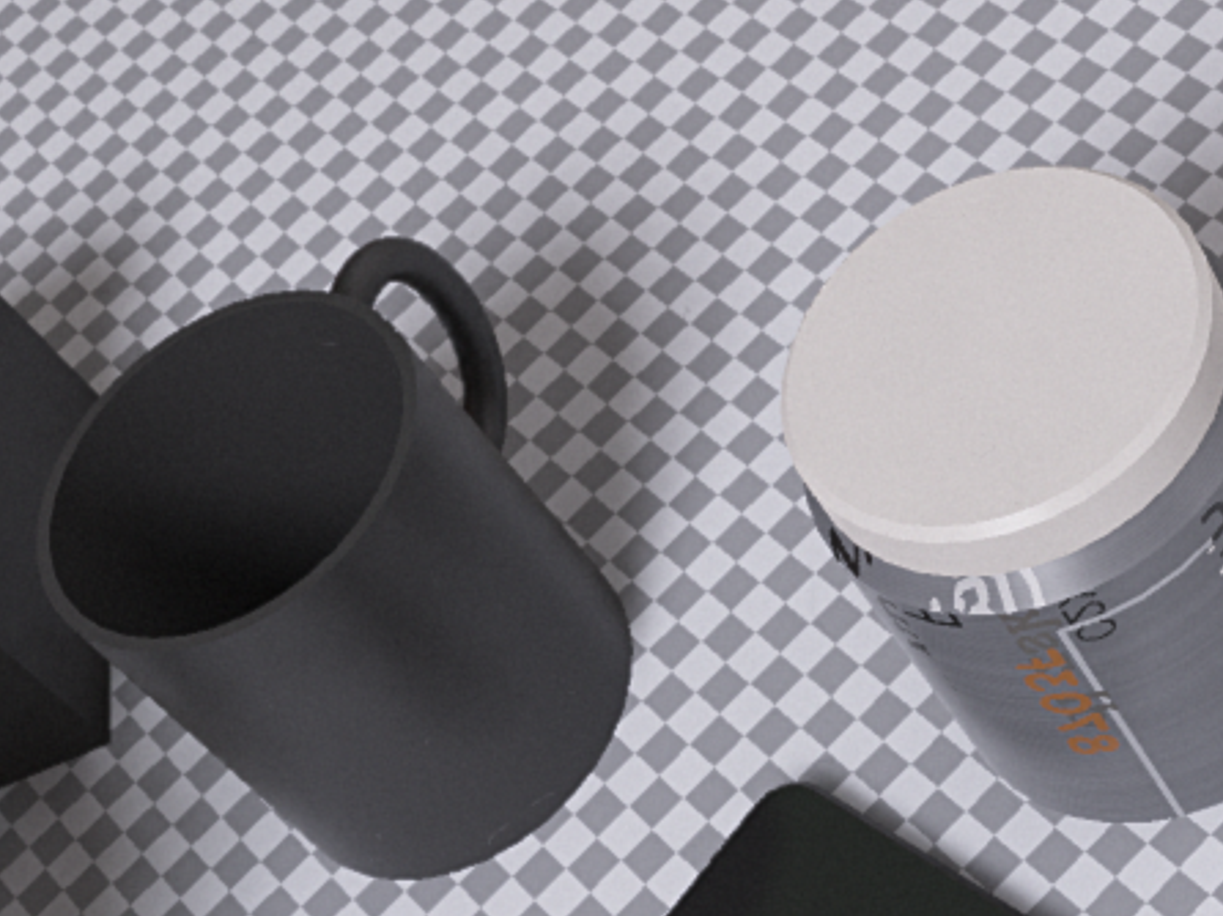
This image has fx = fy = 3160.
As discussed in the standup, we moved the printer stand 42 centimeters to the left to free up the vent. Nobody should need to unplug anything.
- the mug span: 12.7 centimeters
